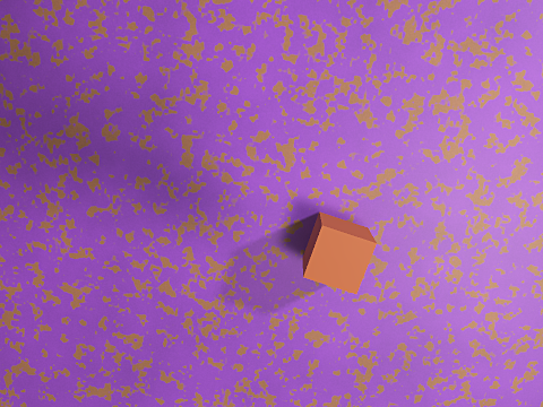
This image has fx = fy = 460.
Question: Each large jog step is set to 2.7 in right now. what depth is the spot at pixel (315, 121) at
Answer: 8.7 in

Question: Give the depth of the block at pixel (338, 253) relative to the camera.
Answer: 8.2 in

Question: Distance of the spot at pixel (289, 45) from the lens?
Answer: 8.4 in

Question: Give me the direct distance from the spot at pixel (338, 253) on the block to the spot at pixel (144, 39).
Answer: 5.3 in

